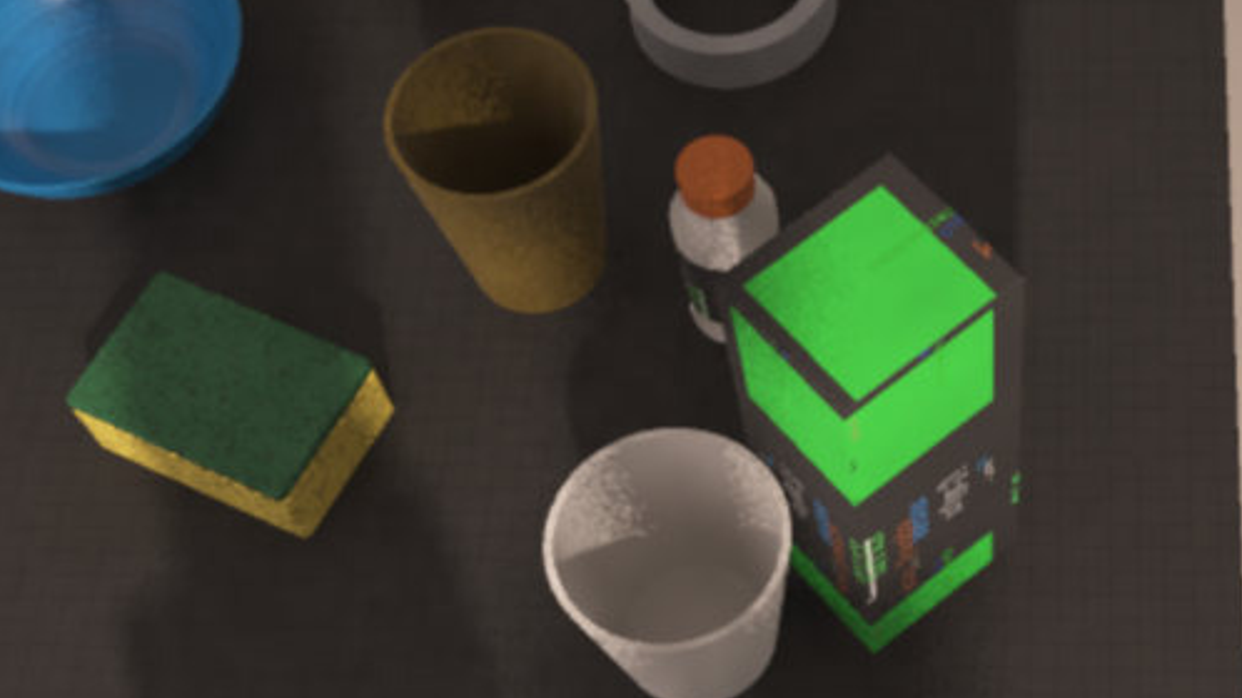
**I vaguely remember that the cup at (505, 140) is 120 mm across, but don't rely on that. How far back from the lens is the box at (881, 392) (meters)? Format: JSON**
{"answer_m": 0.636}

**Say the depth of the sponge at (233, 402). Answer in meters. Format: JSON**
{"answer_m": 0.823}

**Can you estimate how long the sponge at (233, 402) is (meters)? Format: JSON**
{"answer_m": 0.114}

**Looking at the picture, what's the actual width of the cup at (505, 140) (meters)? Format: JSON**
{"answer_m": 0.081}

